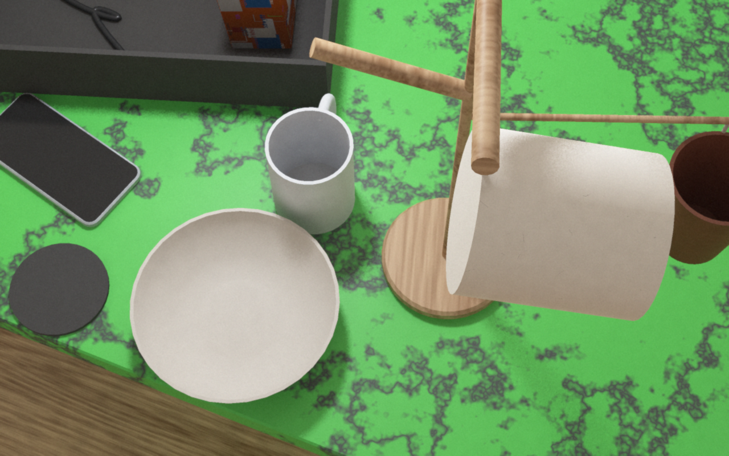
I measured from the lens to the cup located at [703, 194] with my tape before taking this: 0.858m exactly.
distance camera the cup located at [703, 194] 0.858m
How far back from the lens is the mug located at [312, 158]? about 1.069m
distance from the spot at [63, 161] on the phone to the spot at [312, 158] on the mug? about 0.236m
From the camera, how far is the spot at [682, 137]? about 1.091m
